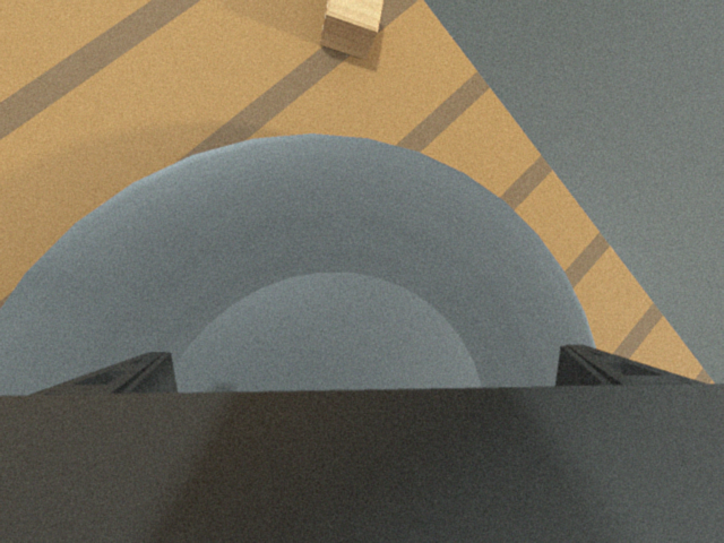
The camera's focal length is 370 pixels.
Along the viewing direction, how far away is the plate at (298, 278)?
16.5 centimeters.
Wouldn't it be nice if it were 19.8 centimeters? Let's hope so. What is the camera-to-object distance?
16.5 centimeters.
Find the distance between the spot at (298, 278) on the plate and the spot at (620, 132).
168.6 centimeters.
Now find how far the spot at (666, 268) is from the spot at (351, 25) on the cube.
176.9 centimeters.
